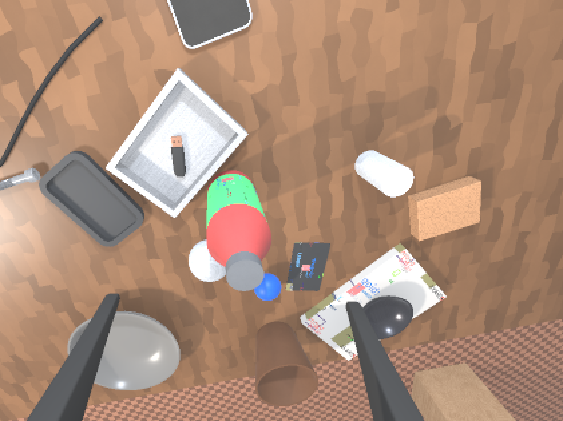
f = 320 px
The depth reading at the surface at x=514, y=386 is 214.2 centimeters.
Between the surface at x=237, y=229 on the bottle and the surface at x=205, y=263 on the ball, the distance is 13.5 centimeters.
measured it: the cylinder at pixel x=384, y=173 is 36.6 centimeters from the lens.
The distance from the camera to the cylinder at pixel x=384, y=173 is 36.6 centimeters.
